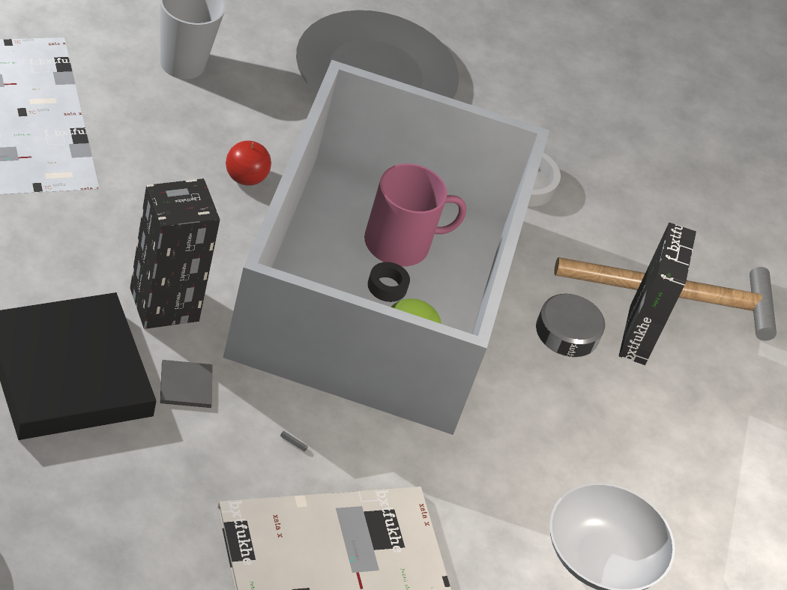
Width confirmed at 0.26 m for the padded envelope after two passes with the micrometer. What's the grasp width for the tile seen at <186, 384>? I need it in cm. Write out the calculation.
Depth ≈ 229.6 cm
Edge pixels: (161, 381), (211, 386)
Size in the image = √((211 − 161)² + (386 − 381)²) = 50 px
Focal length ≈ 1890 px
Actual size = depth × size in the image / focal length = 229.6 × 50 / 1890 = 6.1 cm
